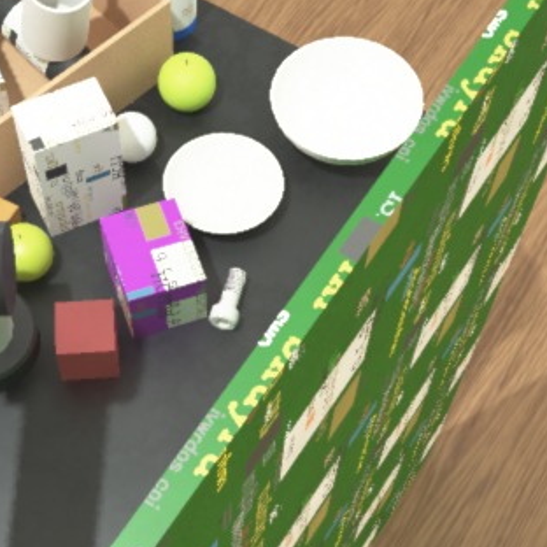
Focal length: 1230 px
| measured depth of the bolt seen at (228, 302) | 134 cm. |
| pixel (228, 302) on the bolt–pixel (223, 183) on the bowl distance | 17 cm. |
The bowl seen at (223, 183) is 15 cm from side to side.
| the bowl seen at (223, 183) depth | 157 cm. |
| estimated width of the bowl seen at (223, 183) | 15 cm. |
